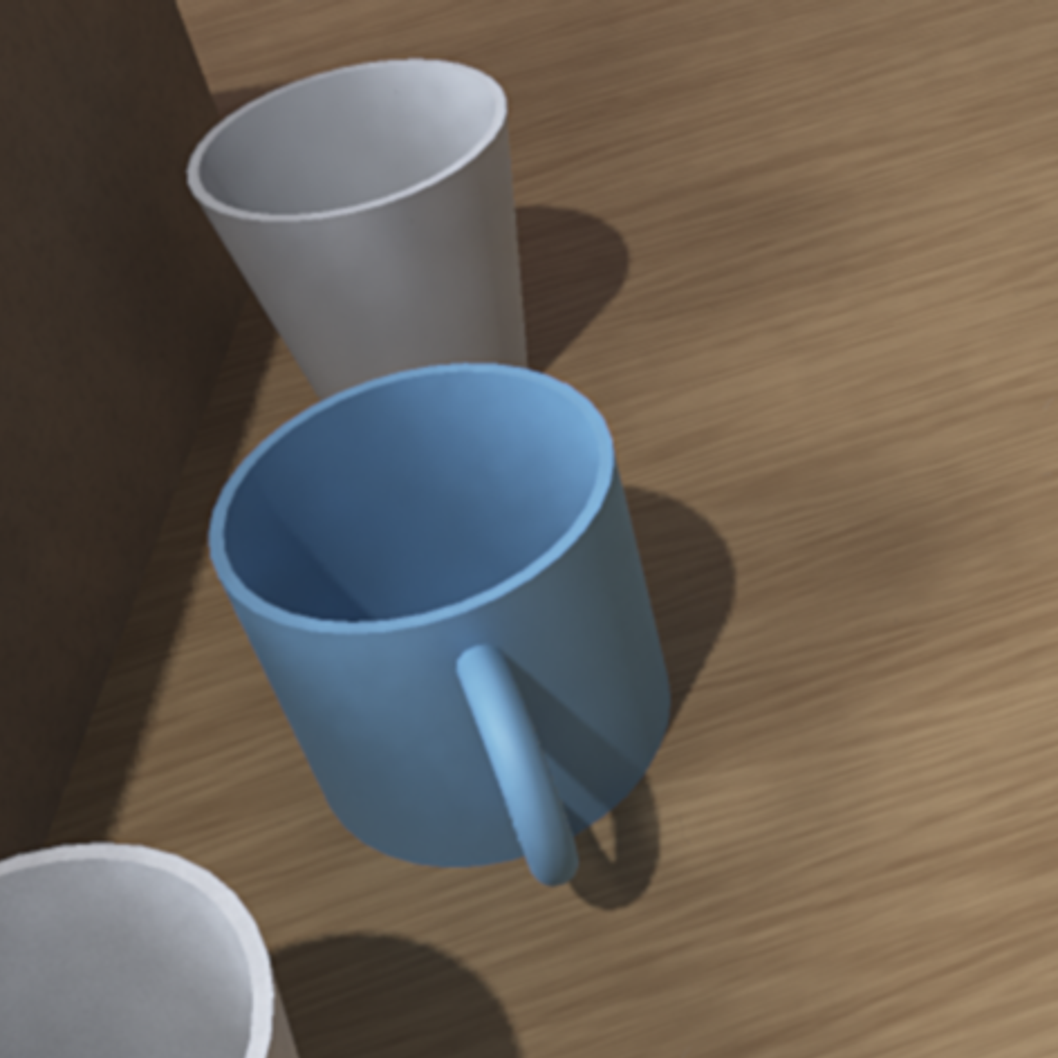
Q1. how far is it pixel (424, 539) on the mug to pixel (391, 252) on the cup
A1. 3.2 inches.

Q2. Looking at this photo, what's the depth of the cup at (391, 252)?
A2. 16.8 inches.

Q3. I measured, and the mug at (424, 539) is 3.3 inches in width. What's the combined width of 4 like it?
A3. 13.2 inches.

